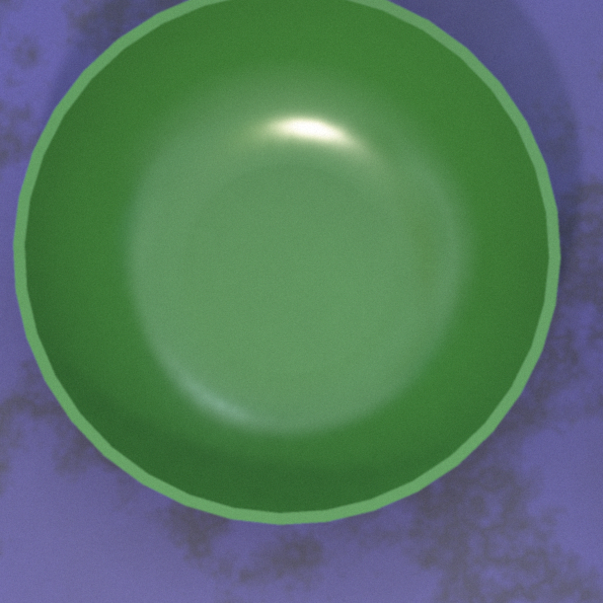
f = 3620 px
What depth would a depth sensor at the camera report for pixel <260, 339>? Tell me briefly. Depth: 99 cm.
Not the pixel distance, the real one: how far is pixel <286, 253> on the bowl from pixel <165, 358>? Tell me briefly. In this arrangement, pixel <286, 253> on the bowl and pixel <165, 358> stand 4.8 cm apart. It's 4.8 cm, as stated.
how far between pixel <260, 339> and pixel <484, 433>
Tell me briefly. 8.4 cm
